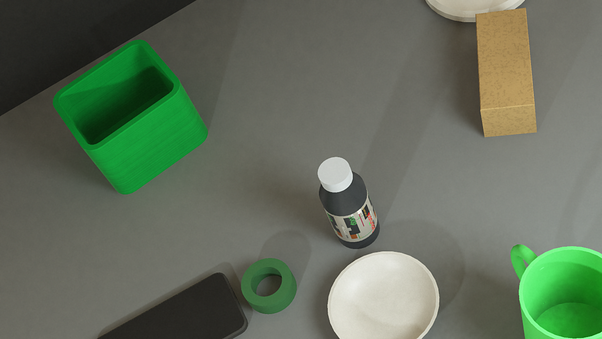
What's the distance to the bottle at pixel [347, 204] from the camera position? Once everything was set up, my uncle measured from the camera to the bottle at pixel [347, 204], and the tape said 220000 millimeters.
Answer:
Roughly 837 millimeters. The 220000 millimeters figure must have the wrong number or unit.
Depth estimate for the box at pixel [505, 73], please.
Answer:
913 millimeters
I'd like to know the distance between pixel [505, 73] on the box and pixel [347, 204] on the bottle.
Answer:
220 millimeters
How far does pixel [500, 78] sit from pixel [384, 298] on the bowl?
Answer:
250 millimeters
